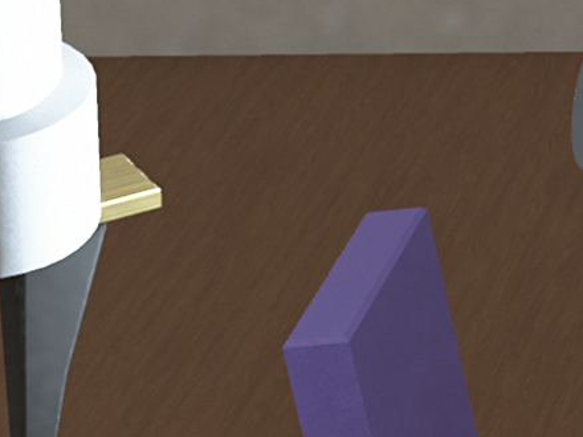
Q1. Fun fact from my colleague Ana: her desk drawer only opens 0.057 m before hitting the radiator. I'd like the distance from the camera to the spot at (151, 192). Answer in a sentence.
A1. The spot at (151, 192) has a depth from the camera of 0.974 m.

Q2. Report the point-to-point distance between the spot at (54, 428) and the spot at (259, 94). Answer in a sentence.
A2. The segment joining the spot at (54, 428) and the spot at (259, 94) has a length of 3.392 m.

